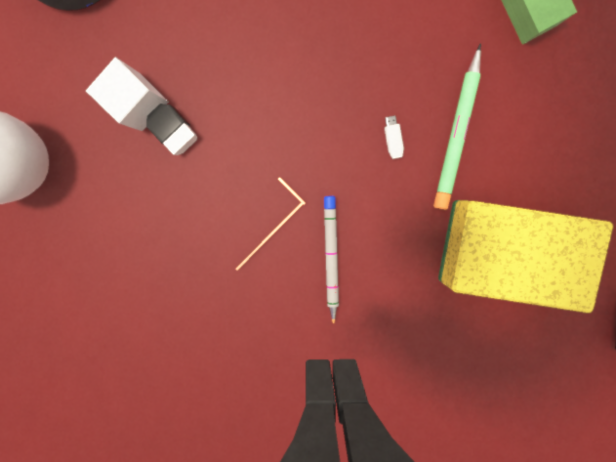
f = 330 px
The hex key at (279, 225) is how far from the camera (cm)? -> 26.2
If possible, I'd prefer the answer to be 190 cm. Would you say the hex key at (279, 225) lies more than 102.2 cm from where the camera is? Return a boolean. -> False
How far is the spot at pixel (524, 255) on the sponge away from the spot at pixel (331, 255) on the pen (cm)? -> 13.7
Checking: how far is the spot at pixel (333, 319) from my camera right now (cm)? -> 26.7
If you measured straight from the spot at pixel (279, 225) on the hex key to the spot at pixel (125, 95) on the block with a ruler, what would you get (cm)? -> 14.2
